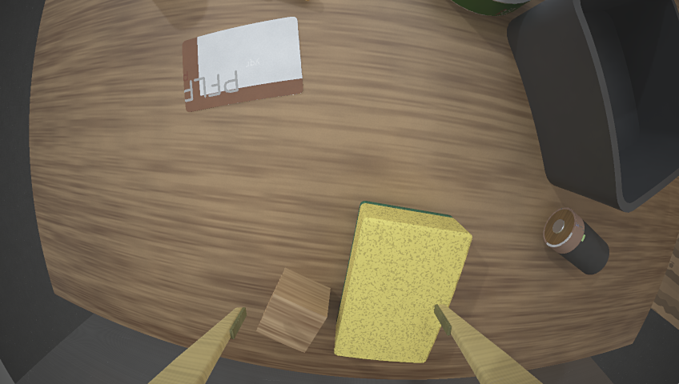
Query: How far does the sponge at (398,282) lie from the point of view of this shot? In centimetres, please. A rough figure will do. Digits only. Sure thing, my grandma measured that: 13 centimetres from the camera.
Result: 13
